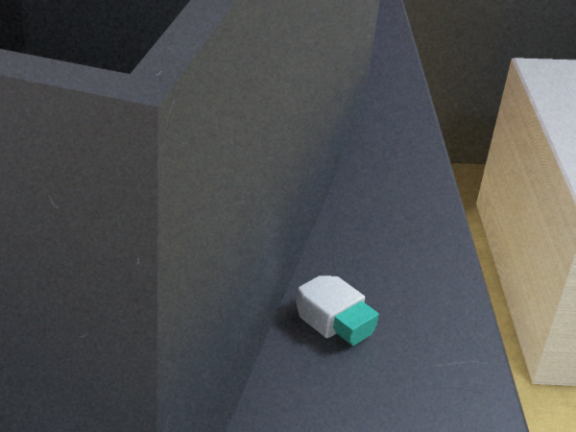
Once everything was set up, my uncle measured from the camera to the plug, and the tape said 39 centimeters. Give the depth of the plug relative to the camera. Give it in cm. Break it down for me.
Depth = 39.0 cm (your figure)
No estimate is needed, so the answer is 39.0 cm.
